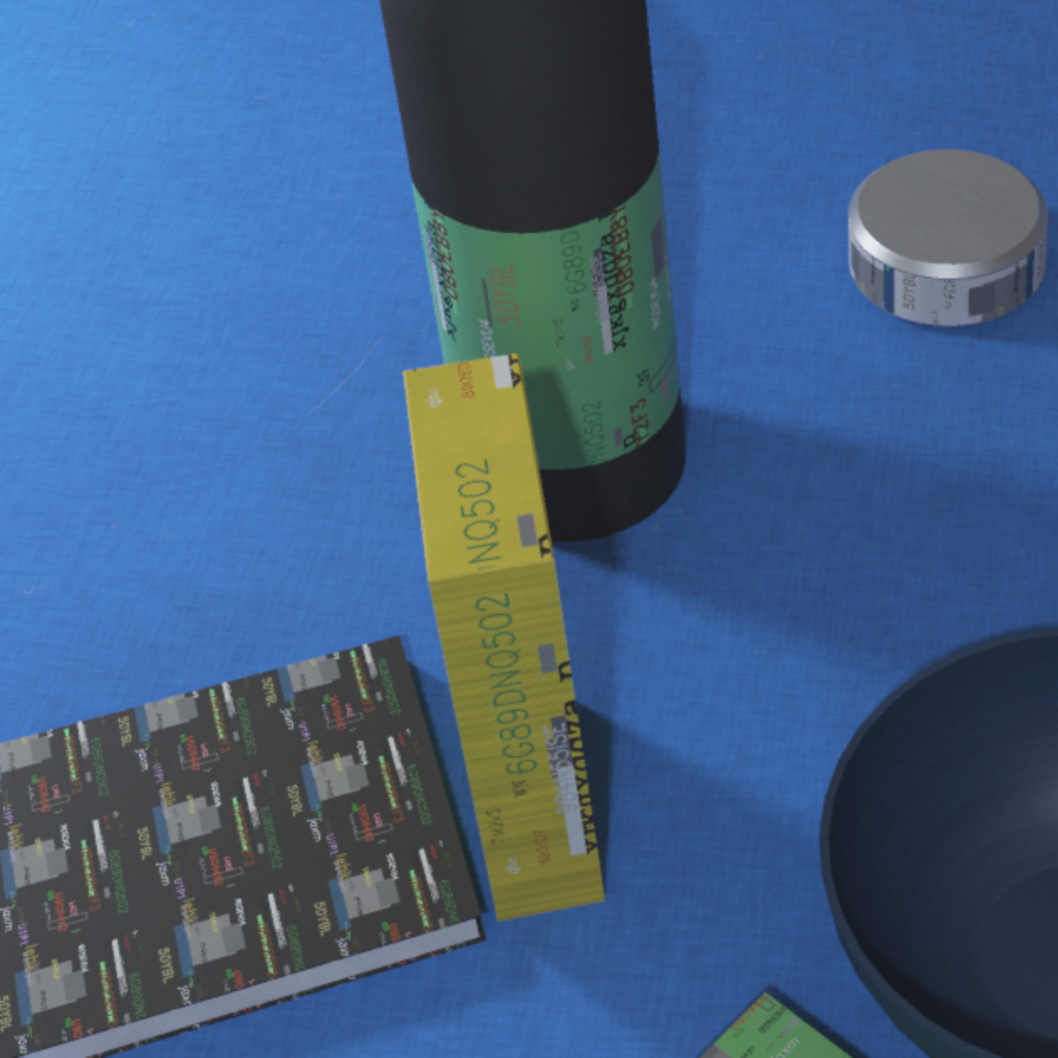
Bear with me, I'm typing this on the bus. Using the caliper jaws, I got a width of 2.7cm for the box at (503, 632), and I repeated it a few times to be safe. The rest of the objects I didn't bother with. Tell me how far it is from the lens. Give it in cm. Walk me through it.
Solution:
Real span ≈ 2.7 cm, as given
Edges: (443, 647), (564, 628)
Span in pixels = √((564 − 443)² + (647 − 628)²) = 122 px
Focal length ≈ 2390 px
Depth = focal length × real span ÷ span in pixels = 2390 × 2.7 ÷ 122 = 52.9 cm
